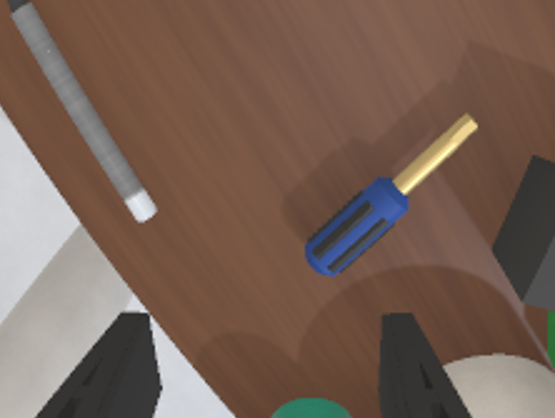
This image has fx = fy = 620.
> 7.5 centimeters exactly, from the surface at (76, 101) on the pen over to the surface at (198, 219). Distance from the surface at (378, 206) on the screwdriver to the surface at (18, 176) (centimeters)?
98
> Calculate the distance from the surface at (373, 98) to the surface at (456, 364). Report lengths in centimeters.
14.1
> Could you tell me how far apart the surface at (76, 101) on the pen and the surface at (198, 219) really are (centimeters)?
7.5
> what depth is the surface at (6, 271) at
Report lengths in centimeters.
115.8
